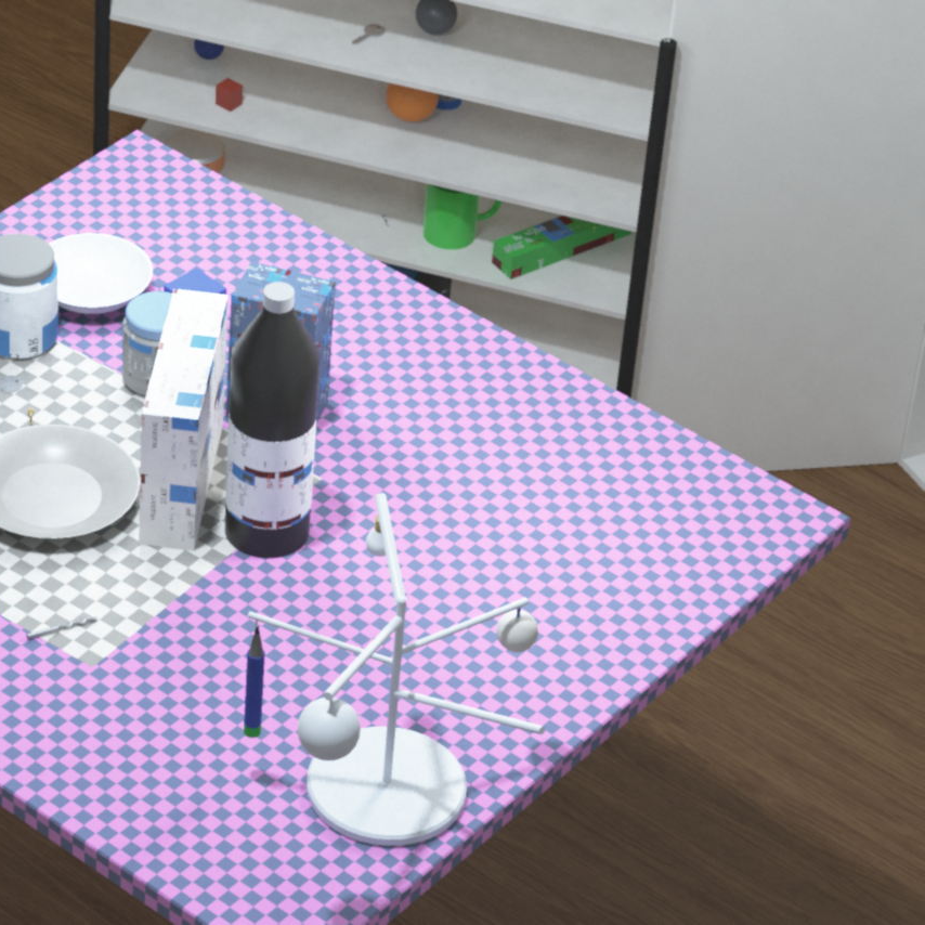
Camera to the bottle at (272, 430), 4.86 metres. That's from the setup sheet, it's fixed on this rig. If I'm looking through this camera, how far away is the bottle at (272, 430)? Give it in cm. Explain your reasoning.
Depth ~ 486.0 cm (given)
No estimate is needed, so the answer is 486.0 cm.
